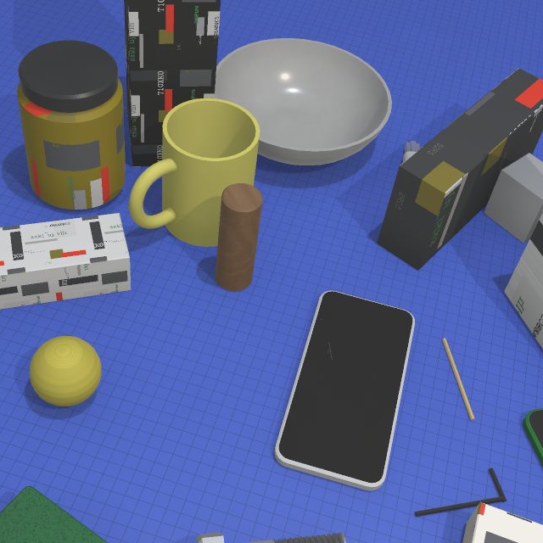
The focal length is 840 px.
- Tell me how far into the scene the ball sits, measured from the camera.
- Around 51.2 cm.
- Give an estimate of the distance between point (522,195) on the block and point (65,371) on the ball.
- Roughly 37.3 cm in a straight line.
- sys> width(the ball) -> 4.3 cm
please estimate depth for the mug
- That's 58.8 cm.
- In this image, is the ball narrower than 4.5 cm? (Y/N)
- Y
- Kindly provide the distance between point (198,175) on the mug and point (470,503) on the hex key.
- Straight line: 28.1 cm.
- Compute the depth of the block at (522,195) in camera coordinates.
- The depth is 65.7 cm.
